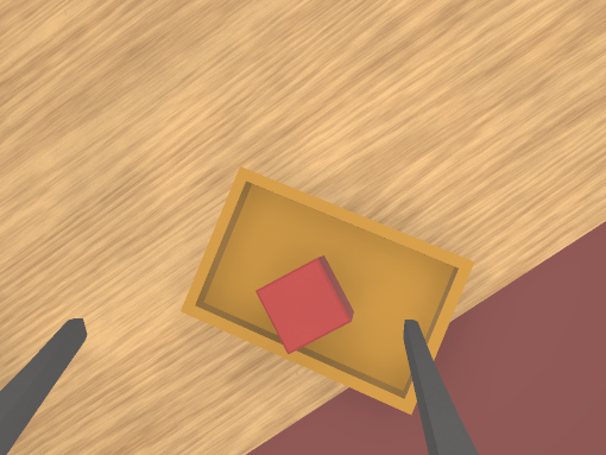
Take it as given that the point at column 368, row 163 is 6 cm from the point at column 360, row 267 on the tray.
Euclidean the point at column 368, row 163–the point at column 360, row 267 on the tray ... 6 cm.
